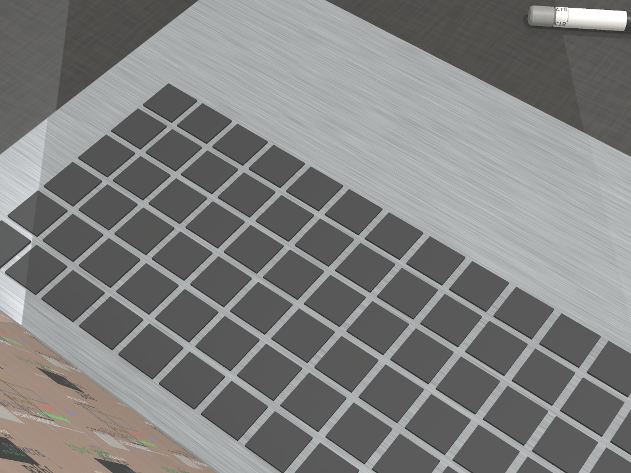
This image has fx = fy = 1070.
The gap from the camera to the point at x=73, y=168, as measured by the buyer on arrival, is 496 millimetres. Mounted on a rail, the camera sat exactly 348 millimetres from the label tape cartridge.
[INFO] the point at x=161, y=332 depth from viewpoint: 443 millimetres.
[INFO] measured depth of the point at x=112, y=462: 284 millimetres.
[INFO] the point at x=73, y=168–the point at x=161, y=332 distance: 101 millimetres.
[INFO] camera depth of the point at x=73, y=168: 496 millimetres.
